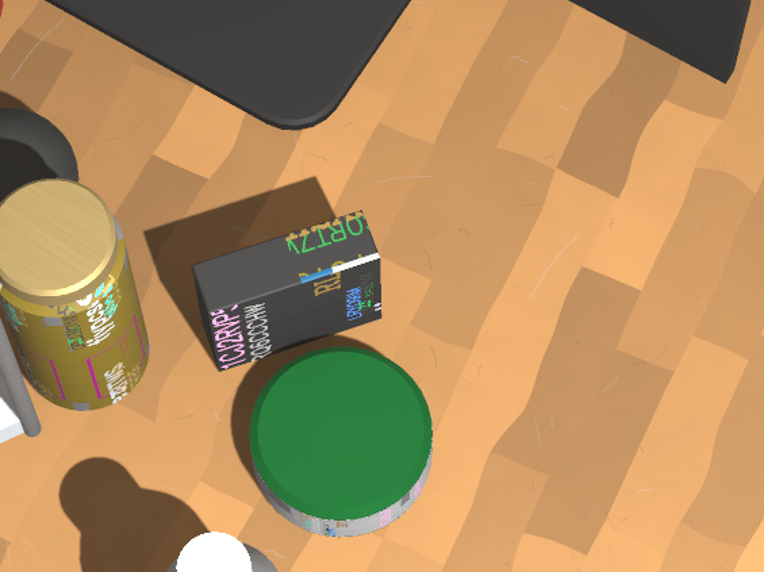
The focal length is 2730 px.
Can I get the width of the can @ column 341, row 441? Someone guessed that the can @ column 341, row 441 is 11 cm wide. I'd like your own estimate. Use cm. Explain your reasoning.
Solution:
Depth ≈ 125.9 cm
Endpoints: (250, 441), (432, 441)
Size in pixels = 432 − 250 = 182 px
Real size = depth × size in pixels ÷ focal length = 125.9 × 182 ÷ 2730 = 8.4 cm
